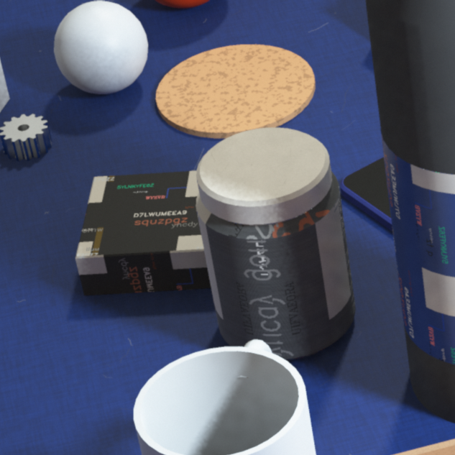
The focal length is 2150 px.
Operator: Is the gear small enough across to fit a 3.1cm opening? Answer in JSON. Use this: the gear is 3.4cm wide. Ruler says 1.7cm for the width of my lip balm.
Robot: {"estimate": false}
